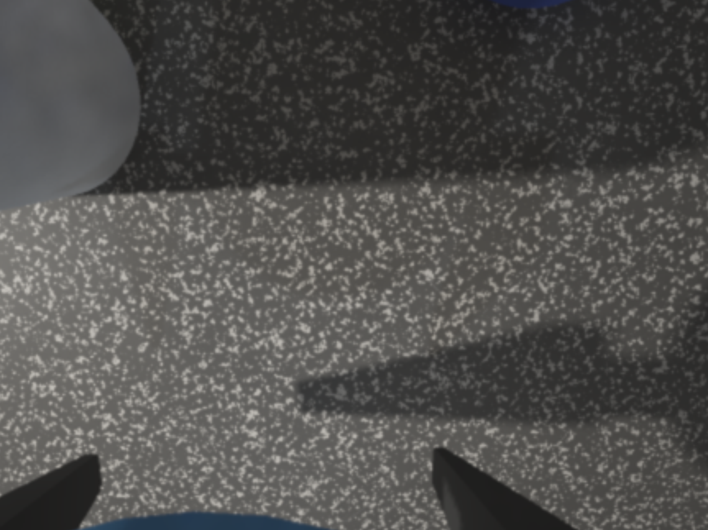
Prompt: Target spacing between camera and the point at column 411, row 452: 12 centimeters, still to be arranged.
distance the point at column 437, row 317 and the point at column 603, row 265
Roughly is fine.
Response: 5 centimeters.

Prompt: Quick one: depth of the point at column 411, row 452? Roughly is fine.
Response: 15 centimeters.

